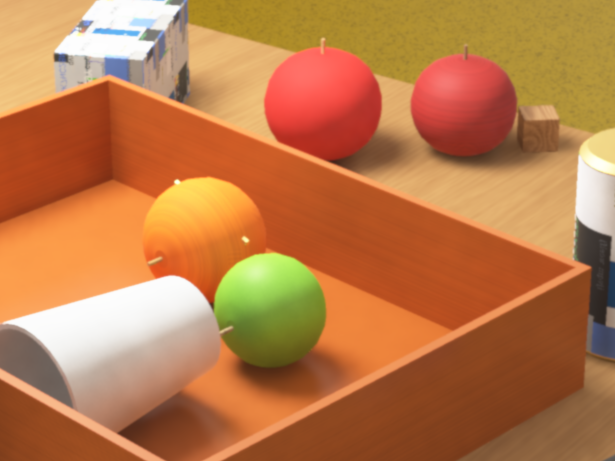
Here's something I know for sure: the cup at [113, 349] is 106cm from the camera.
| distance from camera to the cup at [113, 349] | 106cm. |
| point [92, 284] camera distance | 126cm. |
